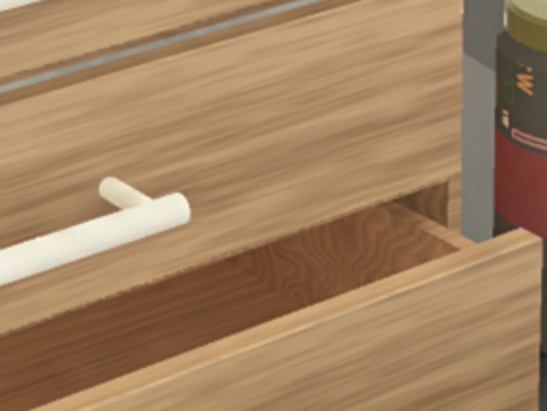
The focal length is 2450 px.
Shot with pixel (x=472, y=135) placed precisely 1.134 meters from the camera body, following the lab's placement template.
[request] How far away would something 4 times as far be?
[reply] 4.536 meters.
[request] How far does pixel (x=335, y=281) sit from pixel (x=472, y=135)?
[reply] Around 0.214 meters.
